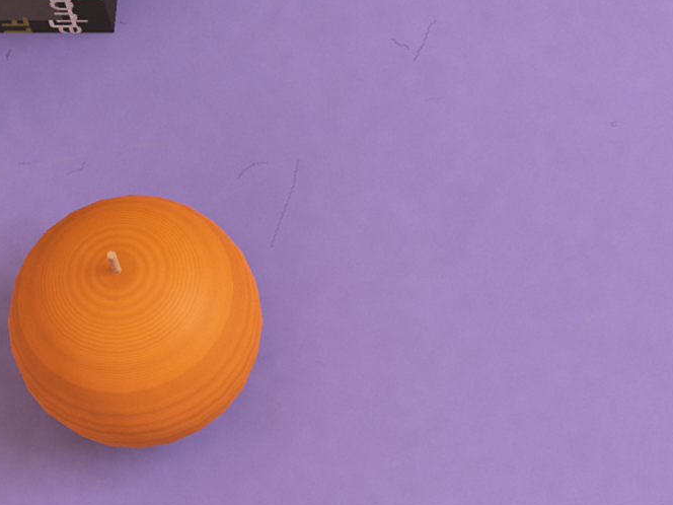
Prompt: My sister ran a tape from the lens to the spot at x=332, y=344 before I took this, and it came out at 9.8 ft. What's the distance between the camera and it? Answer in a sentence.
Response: You said it's 9.8 ft.

